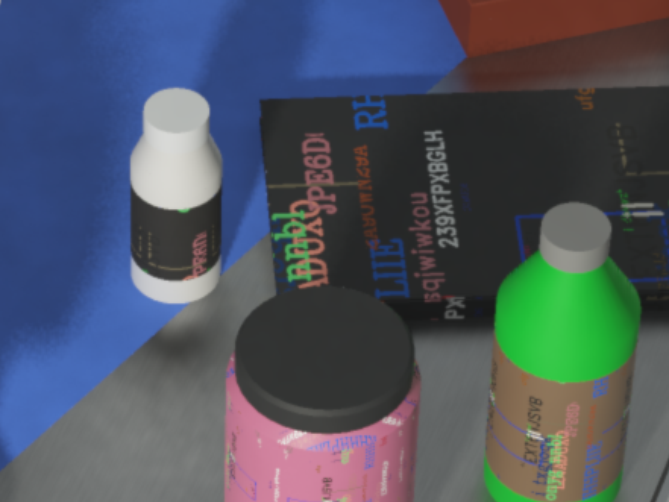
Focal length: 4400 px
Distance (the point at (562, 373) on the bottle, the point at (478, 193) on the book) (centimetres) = 22
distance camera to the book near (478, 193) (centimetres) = 211
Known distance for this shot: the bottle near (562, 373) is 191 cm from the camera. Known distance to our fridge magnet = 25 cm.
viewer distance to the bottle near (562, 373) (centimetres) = 191
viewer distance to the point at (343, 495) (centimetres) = 189
